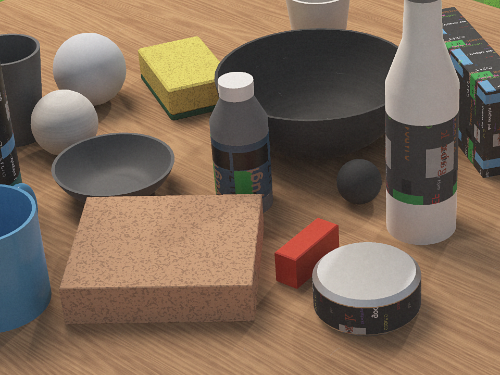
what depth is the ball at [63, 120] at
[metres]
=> 1.245
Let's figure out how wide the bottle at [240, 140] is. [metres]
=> 0.049
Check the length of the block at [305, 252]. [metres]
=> 0.068
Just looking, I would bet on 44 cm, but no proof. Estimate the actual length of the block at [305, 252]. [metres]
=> 0.068
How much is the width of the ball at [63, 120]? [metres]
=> 0.061
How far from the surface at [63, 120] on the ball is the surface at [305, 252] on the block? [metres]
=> 0.296
